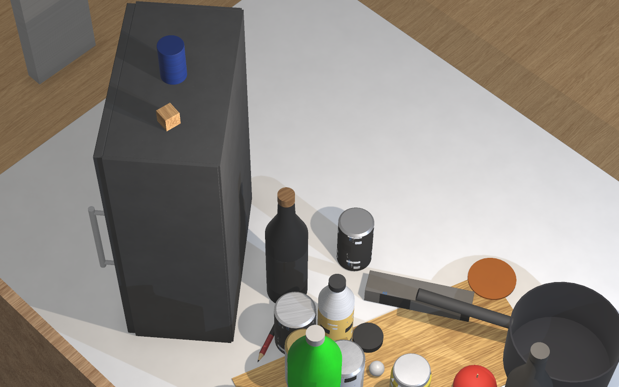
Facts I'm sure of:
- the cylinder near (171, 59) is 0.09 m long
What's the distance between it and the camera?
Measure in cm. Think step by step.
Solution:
Real size ≈ 9.0 cm (given)
Edges: (169, 35), (174, 84)
Size in pixels = √((174 − 169)² + (84 − 35)²) = 49 px
Focal length ≈ 1340 px
Depth = focal length × real size / size in pixels = 1340 × 9.0 / 49 = 246.1 cm
